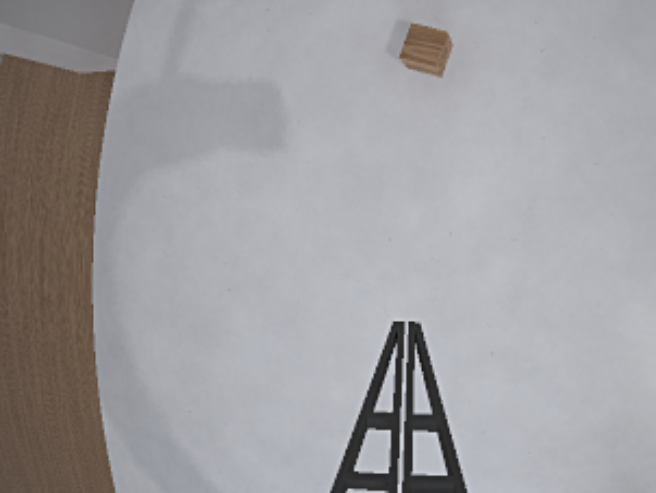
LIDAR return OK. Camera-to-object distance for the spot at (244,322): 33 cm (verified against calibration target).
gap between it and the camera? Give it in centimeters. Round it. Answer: 33
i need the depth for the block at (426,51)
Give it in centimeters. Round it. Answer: 23
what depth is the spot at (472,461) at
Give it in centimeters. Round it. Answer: 27
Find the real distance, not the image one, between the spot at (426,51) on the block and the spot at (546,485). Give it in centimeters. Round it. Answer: 31
